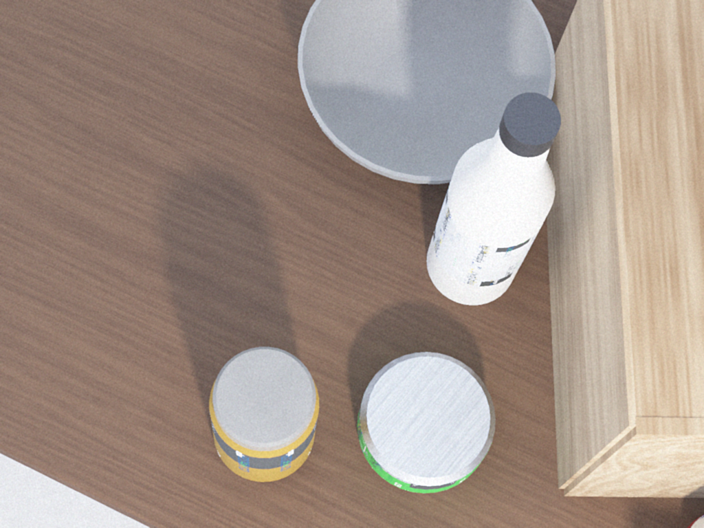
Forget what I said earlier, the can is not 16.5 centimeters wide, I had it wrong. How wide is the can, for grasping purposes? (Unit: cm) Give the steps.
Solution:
Depth ~ 89.2 cm
Edges: (365, 392), (486, 453)
Apparent size = sqrt((486 - 365)**2 + (453 - 392)**2) = 136 px
Focal length ~ 1440 px
Real size = depth * apparent size / focal length = 89.2 * 136 / 1440 = 8.4 cm
